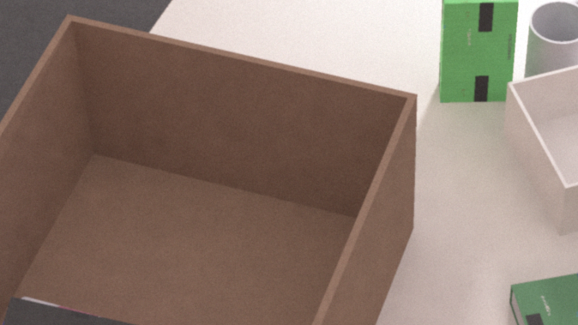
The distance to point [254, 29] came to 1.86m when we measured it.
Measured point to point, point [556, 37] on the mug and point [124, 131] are 0.44m apart.
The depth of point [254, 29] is 1.86m.
